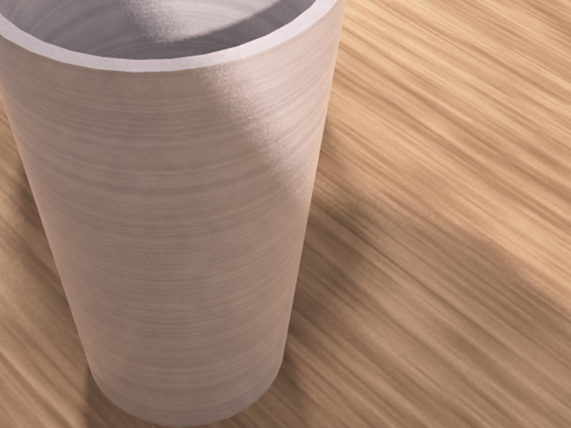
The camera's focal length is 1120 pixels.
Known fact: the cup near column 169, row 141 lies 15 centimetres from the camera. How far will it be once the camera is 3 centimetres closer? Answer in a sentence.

Going by the figure you gave, it's 12 centimetres.

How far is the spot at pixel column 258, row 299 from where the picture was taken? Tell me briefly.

Depth: 19 centimetres.

